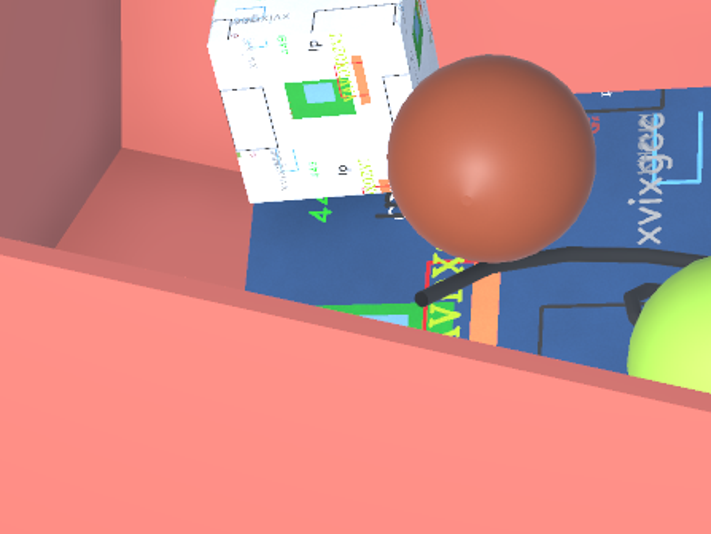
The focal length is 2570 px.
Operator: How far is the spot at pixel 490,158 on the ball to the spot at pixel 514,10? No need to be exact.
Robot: 20 centimeters
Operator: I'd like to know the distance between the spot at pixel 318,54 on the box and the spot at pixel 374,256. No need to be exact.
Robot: 9 centimeters
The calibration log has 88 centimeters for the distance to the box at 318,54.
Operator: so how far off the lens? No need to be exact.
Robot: 88 centimeters
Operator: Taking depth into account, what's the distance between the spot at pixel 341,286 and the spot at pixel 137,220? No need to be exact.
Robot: 13 centimeters
